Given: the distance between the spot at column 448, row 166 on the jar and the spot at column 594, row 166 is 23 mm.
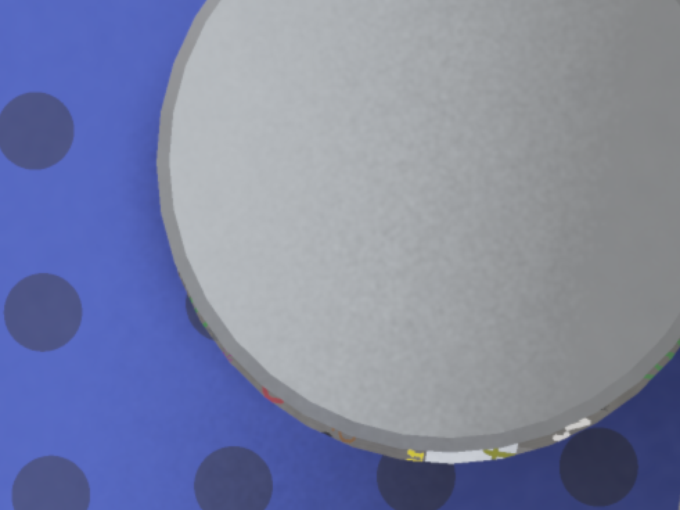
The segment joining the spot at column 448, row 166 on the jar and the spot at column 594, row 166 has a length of 23 mm.
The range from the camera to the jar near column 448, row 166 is 222 mm.
